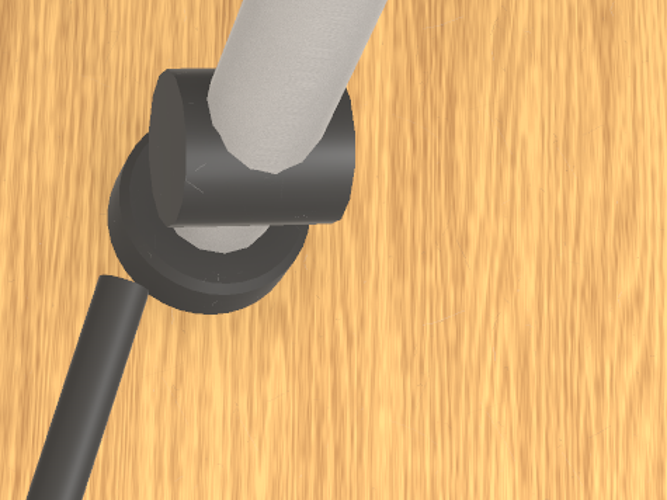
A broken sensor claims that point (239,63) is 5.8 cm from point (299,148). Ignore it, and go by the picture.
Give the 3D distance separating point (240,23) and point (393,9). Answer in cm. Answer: Roughly 25.5 cm in a straight line.
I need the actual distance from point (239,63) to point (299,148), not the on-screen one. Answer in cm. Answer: About 5.6 cm.
